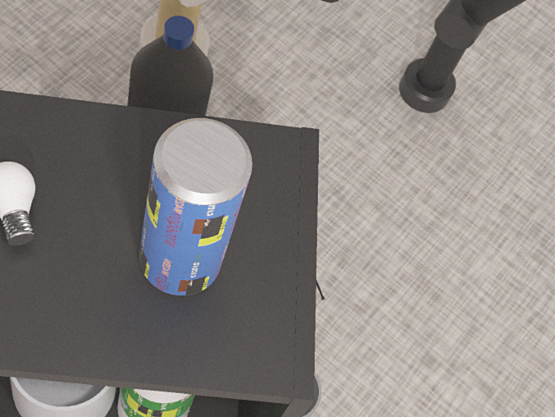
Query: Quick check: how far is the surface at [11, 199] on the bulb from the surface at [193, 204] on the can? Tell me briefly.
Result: That's roughly 15cm.
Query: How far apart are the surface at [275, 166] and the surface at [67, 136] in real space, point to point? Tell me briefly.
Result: Somewhere around 14cm.
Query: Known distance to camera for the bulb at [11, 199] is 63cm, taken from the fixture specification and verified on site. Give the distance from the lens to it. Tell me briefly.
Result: I'll go with the given 63cm.
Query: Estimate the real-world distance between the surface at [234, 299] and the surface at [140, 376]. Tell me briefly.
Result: Straight line: 8cm.
